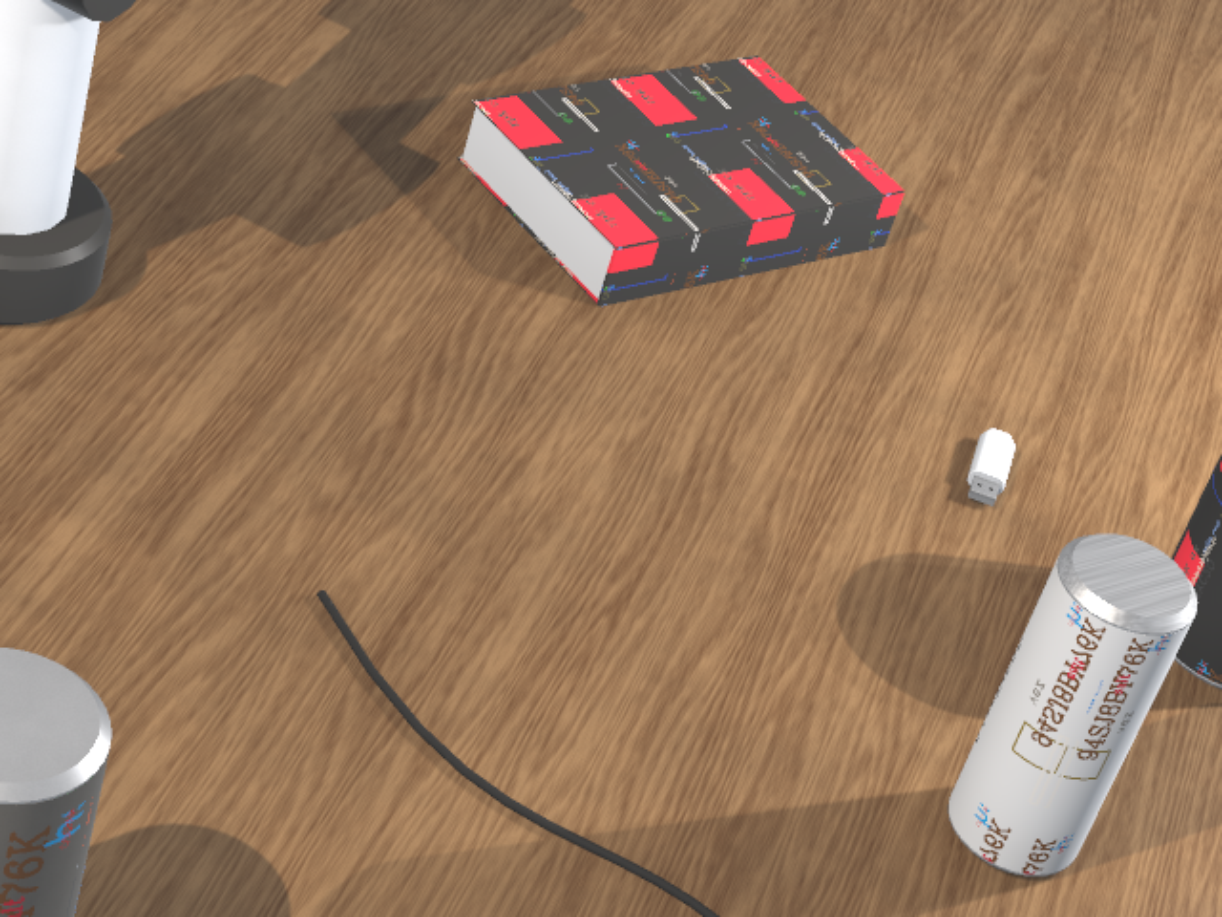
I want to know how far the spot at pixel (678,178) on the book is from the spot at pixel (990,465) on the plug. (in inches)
Estimated: 8.1 inches.

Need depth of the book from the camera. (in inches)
It's roughly 56.1 inches from the lens.

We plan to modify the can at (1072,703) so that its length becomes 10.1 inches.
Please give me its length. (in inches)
Around 5.5 inches, longest side.

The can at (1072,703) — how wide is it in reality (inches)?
It measures about 2.1 inches.

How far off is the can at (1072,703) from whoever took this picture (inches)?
It's about 43.4 inches away.

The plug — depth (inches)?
Looks like 53.1 inches.

